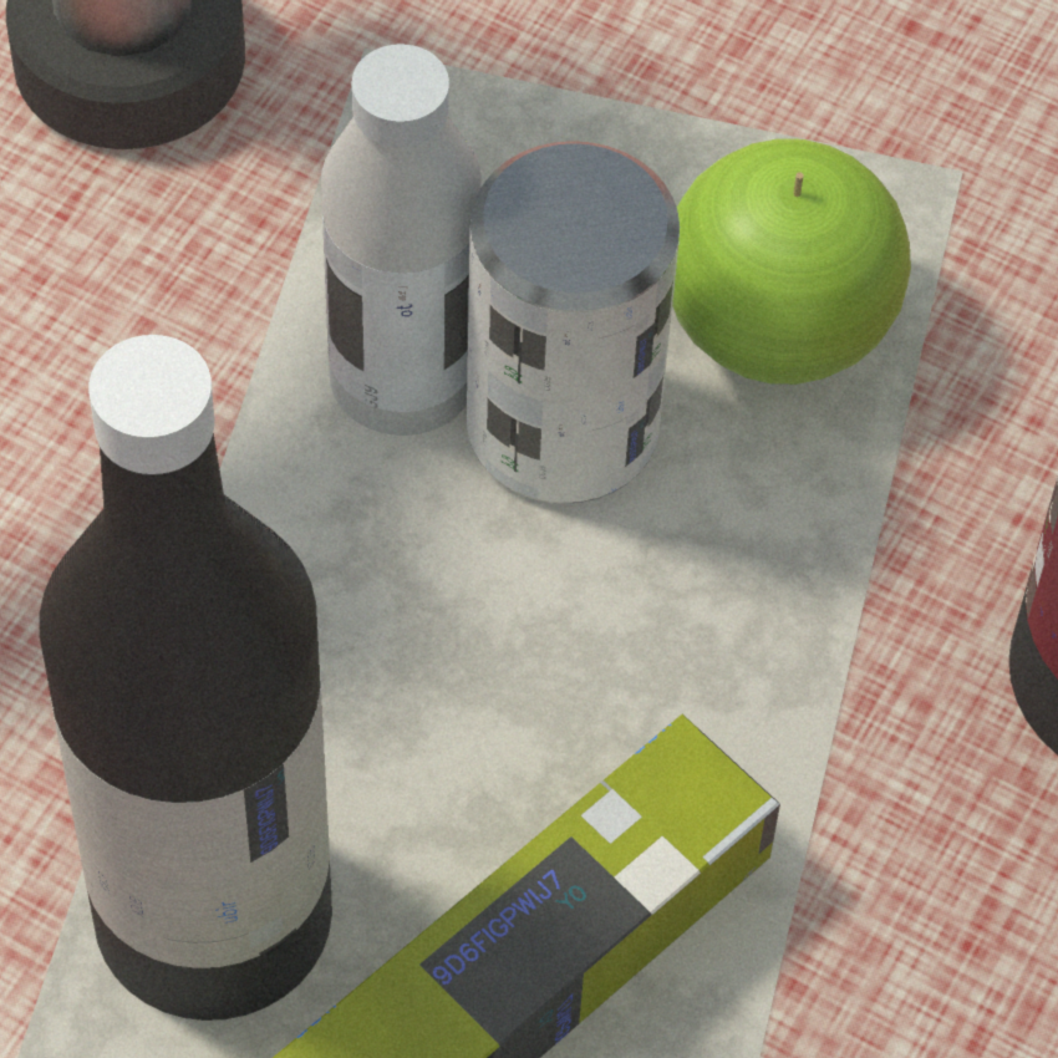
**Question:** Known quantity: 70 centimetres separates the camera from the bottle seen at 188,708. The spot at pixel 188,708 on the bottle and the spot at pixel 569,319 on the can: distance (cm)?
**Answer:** roughly 16.8 centimetres

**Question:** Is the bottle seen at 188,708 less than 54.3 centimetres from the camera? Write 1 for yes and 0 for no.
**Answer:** 0

